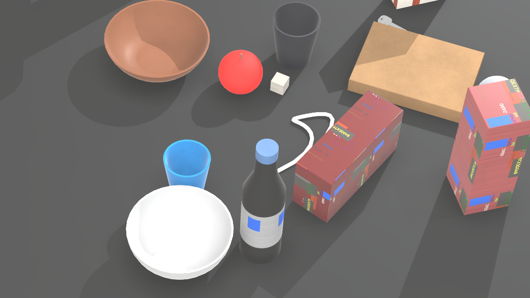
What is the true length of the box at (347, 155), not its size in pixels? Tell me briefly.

About 0.2 metres.

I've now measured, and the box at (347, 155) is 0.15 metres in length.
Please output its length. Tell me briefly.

The answer is 0.15 metres.

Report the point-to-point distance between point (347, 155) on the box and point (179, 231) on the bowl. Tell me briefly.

Straight line: 0.2 metres.

